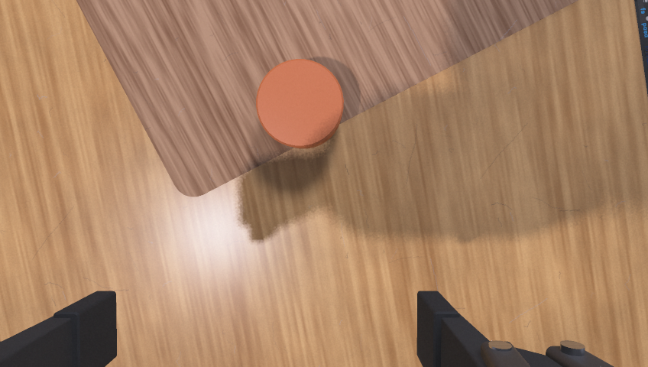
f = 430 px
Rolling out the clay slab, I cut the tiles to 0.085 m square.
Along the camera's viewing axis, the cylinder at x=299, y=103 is 0.208 m out.
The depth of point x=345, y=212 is 0.241 m.
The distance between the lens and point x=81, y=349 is 0.118 m.
